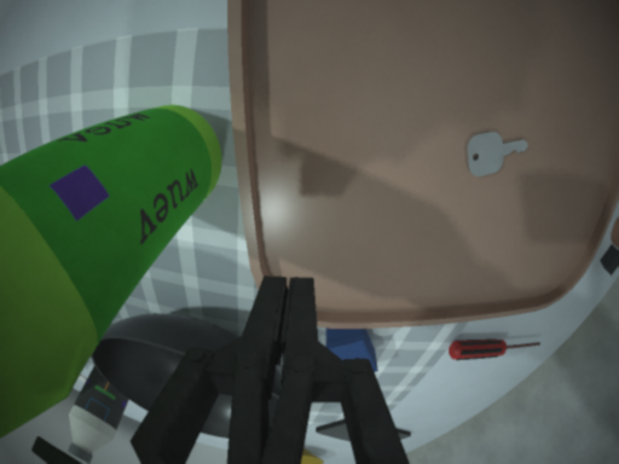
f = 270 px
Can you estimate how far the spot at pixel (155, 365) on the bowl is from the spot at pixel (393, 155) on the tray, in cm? around 27.8 centimeters
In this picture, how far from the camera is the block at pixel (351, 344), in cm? around 17 centimeters
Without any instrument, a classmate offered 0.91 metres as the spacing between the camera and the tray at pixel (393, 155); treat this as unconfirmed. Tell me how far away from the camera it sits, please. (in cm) around 12.5 centimeters
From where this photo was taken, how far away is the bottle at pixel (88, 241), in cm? around 4.7 centimeters
